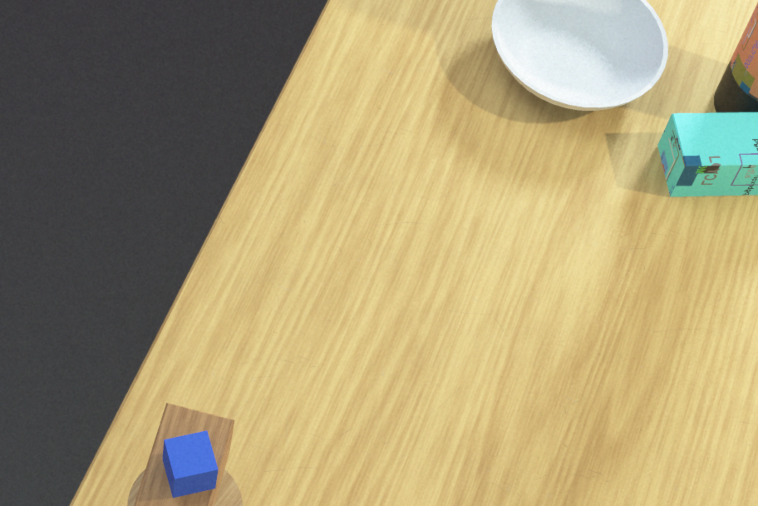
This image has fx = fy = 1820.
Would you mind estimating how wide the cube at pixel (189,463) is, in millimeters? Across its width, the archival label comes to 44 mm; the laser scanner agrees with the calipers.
23 mm

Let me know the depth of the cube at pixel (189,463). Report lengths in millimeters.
839 mm

